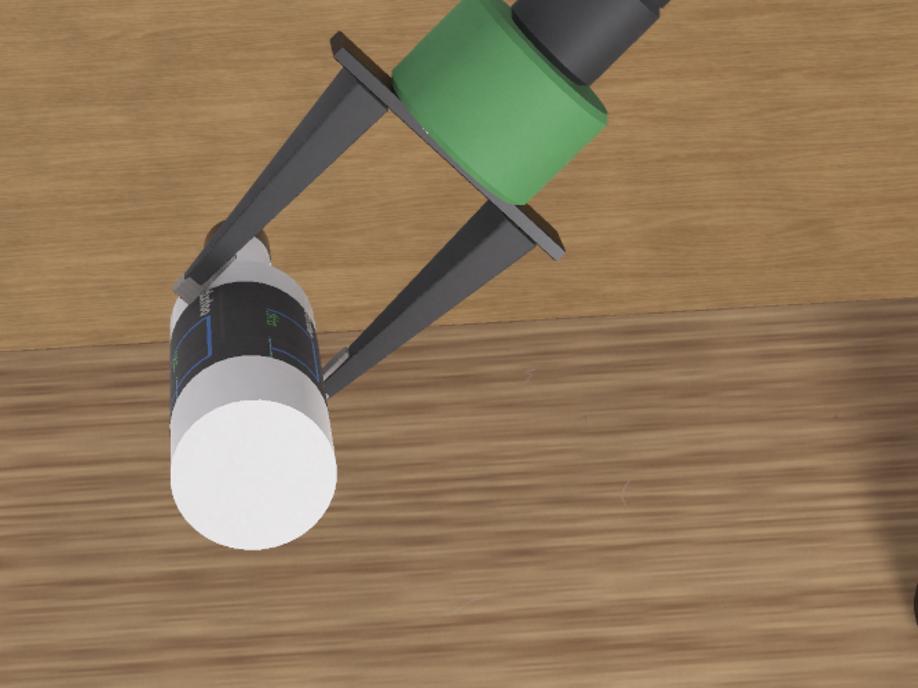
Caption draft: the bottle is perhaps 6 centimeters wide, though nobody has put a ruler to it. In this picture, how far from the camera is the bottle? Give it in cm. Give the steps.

Physical size ≈ 5.7 cm
Edges: (171, 402), (322, 380)
Apparent size = √((322 − 171)² + (402 − 380)²) = 153 px
Focal length ≈ 2350 px
Depth = focal length × physical size / apparent size = 2350 × 5.7 / 153 = 87.5 cm
